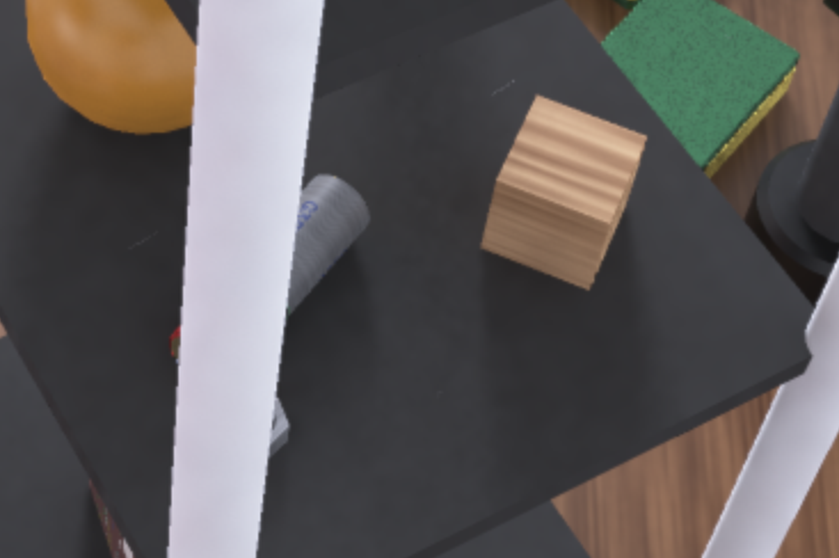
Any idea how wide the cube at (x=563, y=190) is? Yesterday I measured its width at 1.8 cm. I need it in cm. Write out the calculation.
Physical size ≈ 1.8 cm (as stated)
There's nothing to calculate: the width is 1.8 cm.
